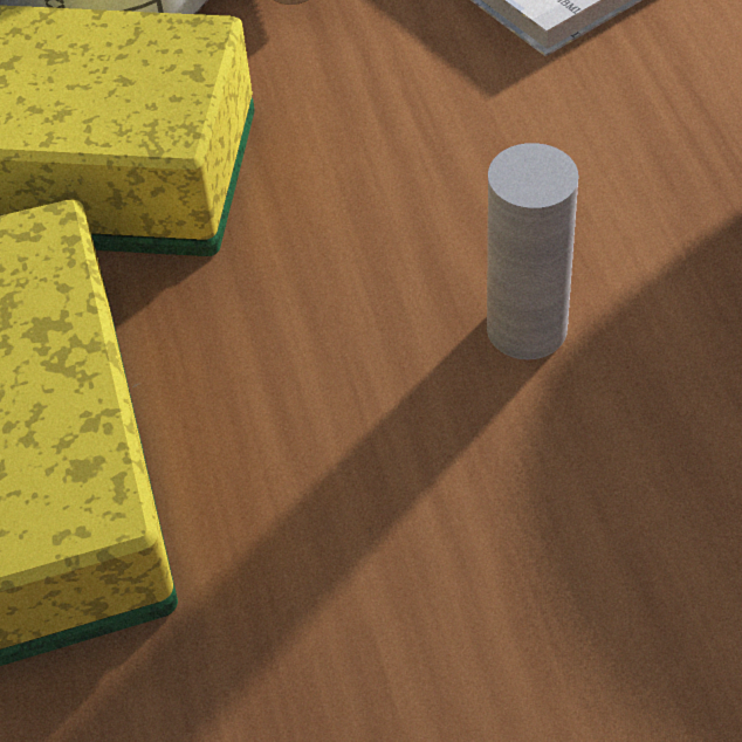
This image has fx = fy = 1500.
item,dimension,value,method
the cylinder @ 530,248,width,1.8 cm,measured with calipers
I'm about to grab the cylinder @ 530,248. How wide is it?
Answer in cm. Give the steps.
True span = 1.8 cm (from the question)
So the width is 1.8 cm.
